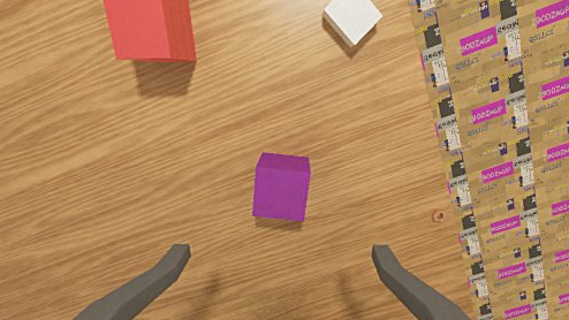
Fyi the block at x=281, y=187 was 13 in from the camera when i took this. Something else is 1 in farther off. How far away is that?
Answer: 14 in
